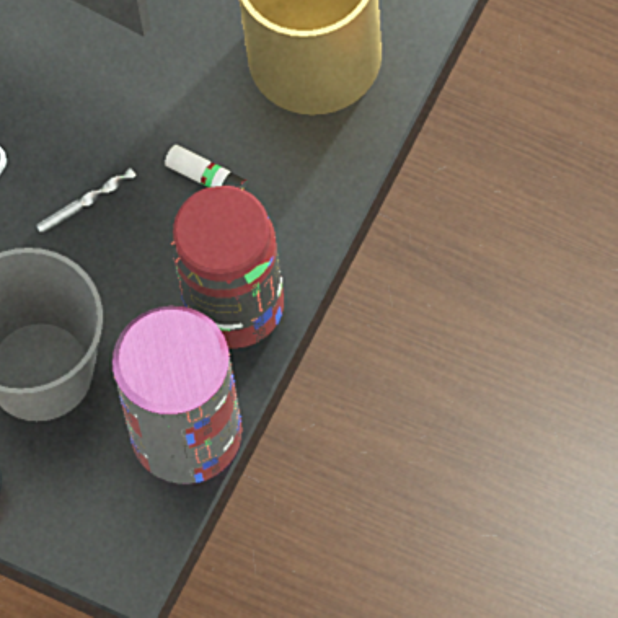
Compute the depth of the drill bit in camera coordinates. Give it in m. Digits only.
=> 2.41
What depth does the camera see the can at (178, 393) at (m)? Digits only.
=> 2.23
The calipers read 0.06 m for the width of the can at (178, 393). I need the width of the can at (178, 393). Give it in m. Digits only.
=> 0.06
